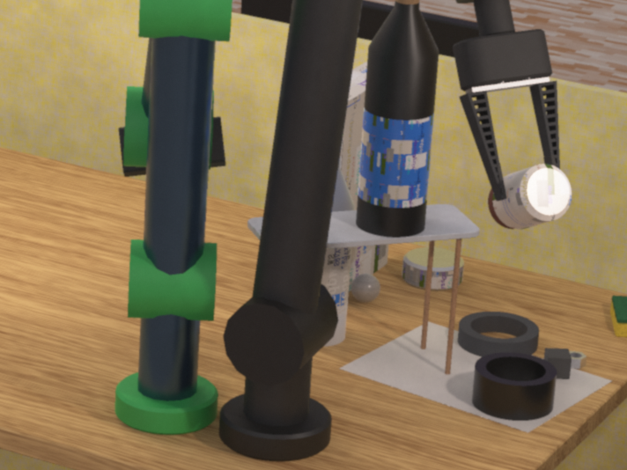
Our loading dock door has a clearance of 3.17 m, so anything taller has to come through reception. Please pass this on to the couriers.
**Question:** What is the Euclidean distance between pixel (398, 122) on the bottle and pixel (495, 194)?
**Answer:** Roughly 0.32 m.

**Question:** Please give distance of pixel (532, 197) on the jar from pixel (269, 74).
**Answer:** Roughly 1.2 m.

